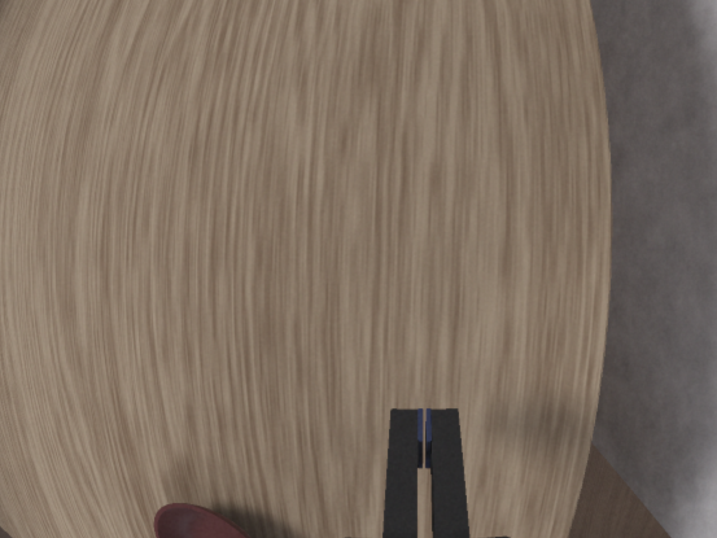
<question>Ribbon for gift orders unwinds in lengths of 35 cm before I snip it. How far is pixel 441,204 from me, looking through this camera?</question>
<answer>about 16.3 cm</answer>
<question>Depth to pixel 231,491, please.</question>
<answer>about 18.9 cm</answer>
